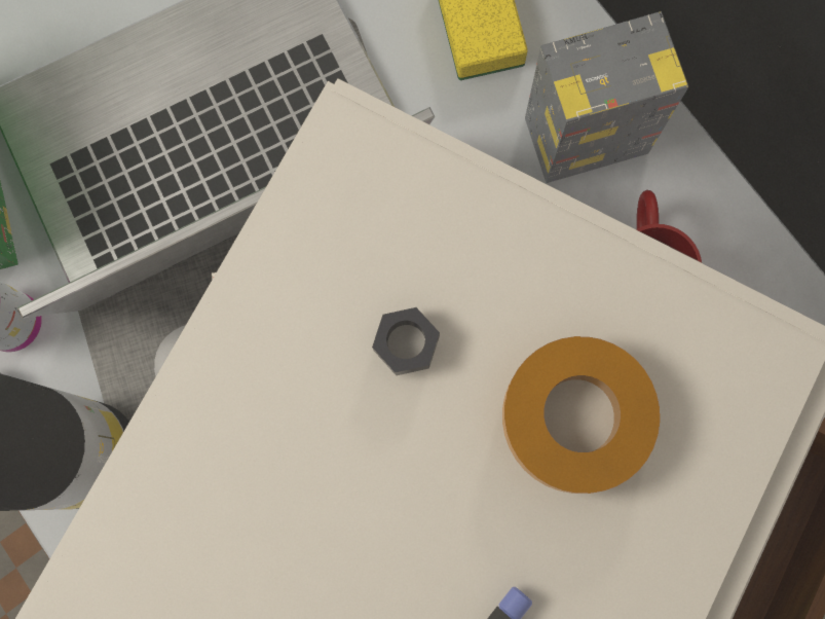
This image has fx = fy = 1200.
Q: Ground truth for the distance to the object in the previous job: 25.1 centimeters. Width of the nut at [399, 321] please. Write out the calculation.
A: Depth ≈ 51.2 cm
Edges: (377, 331), (433, 350)
Span in pixels = √((433 − 377)² + (350 − 331)²) = 59 px
Real span = depth × span in pixels / focal length = 51.2 × 59 / 1200 = 2.5 cm
